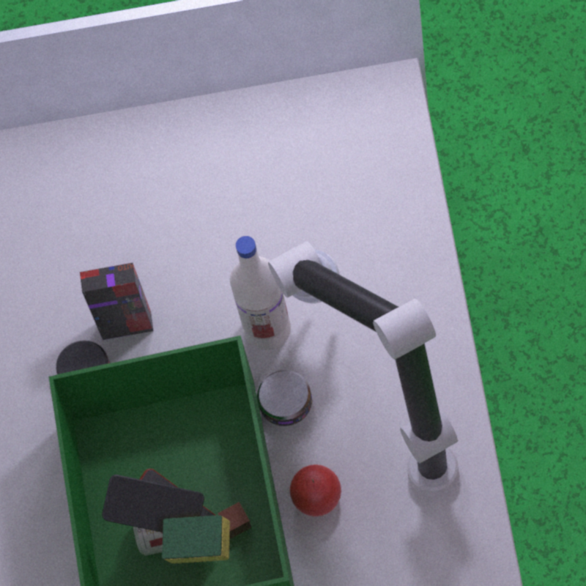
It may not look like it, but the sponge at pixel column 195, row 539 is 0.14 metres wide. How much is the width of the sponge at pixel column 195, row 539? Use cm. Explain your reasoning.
Real size = 14.0 cm, as given
There's nothing to calculate: the width is 14.0 cm.
